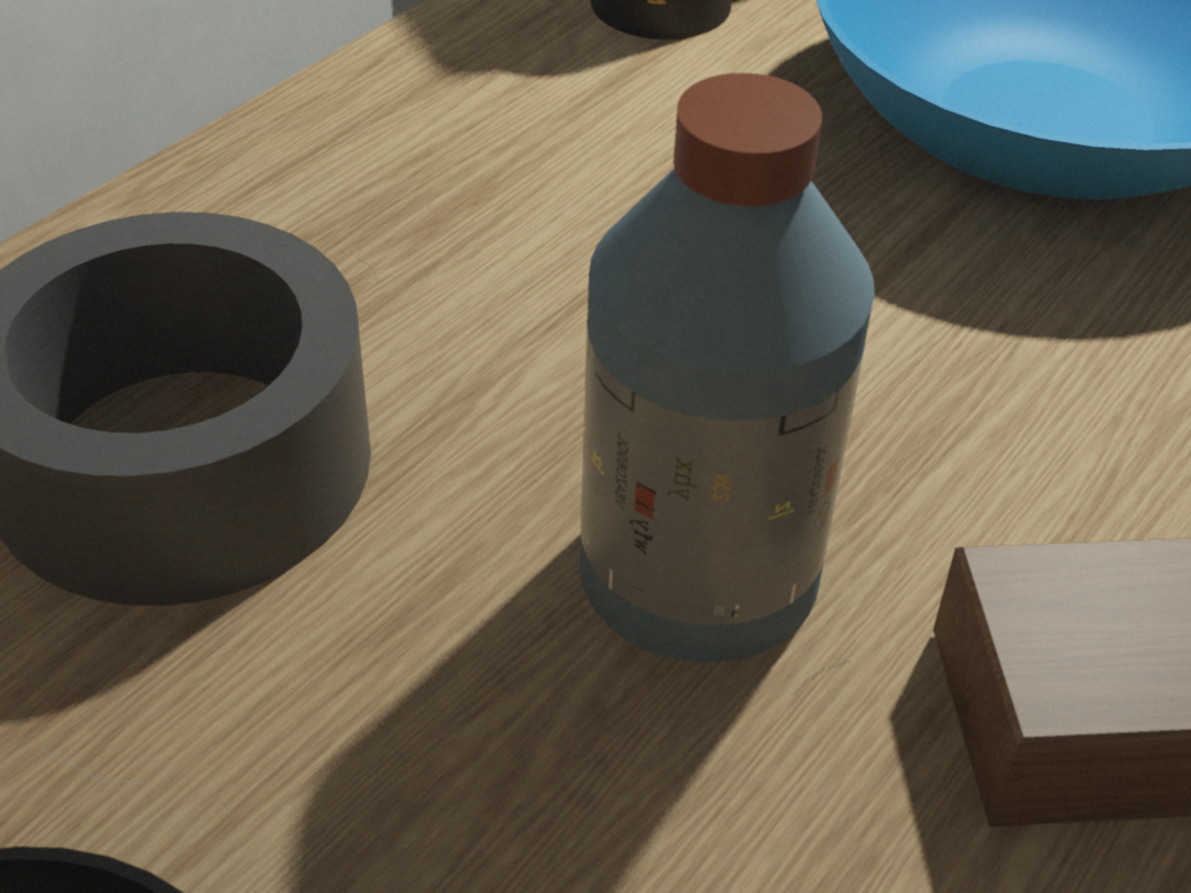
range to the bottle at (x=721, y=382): 346 millimetres
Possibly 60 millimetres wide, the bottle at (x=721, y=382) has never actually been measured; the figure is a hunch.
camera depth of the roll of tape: 393 millimetres
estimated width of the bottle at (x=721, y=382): 62 millimetres
